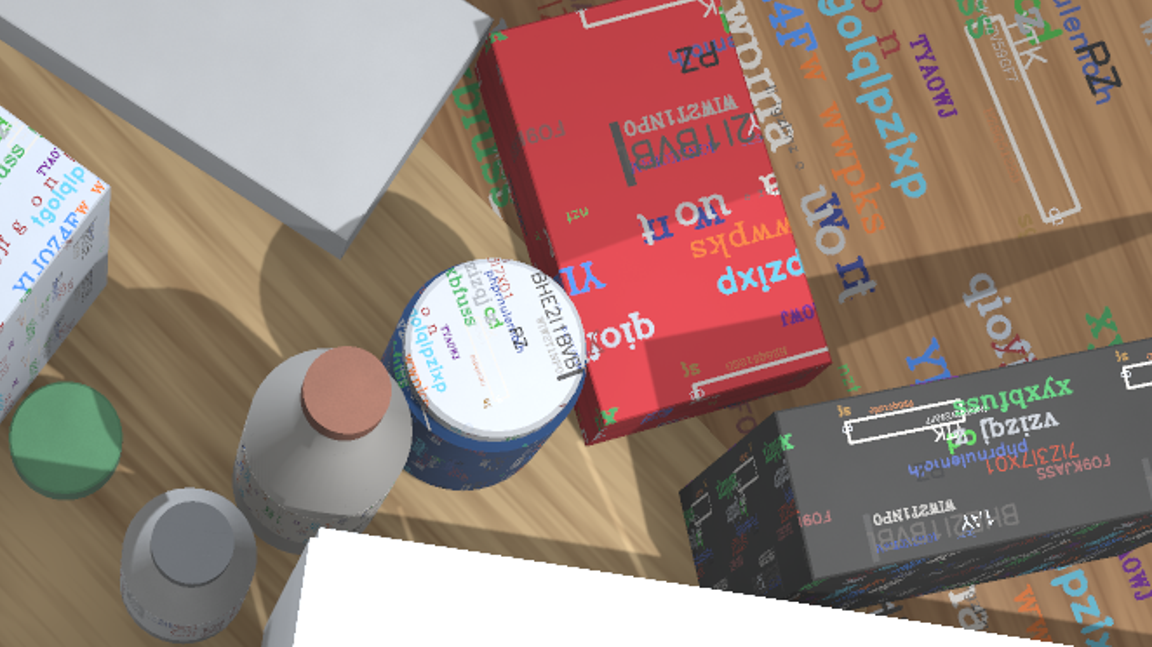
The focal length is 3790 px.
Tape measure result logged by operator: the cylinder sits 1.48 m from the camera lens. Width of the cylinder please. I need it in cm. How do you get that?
Depth ≈ 148.0 cm (your figure)
Edges: (9, 440), (120, 440)
Span in pixels = 120 - 9 = 111 px
Actual span = depth · span in pixels / focal length = 148.0 · 111 / 3790 = 4.3 cm
